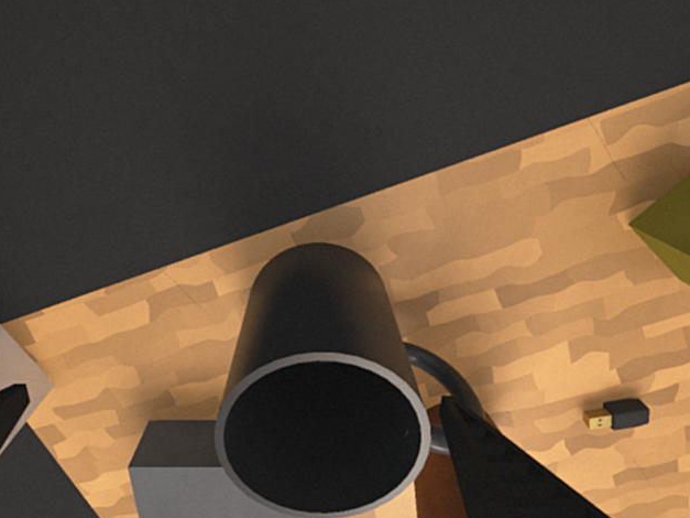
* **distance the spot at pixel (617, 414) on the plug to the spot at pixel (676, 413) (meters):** 0.044
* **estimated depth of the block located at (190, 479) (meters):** 0.239
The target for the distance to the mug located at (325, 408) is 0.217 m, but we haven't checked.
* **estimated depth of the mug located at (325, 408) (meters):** 0.221
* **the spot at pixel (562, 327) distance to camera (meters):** 0.258
